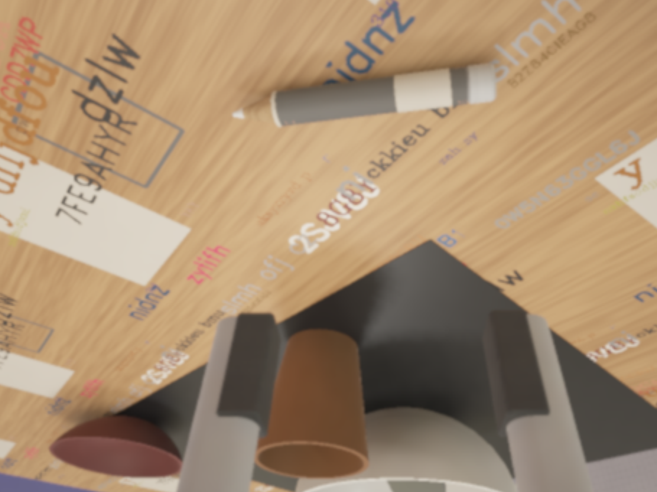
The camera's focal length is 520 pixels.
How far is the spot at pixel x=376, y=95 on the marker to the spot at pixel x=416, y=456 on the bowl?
roughly 0.272 meters

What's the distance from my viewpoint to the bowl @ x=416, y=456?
roughly 0.366 meters

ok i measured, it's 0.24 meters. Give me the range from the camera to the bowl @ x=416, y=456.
0.24 meters

